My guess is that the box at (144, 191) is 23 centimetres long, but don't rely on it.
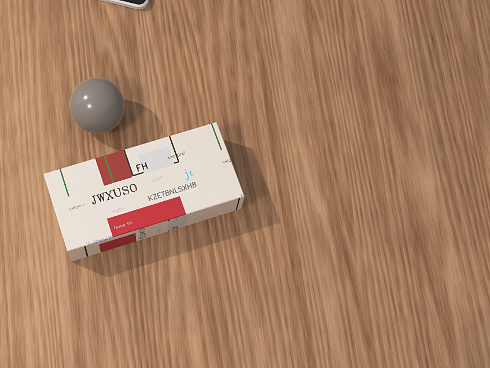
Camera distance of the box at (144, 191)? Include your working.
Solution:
Real size ≈ 18.0 cm
Opposite edges: (57, 217), (232, 163)
Size in pixels = sqrt((232 - 57)^2 + (217 - 163)^2) = 183 px
Focal length ≈ 890 px
Depth = focal length * real size / size in pixels = 890 * 18.0 / 183 = 87.5 cm
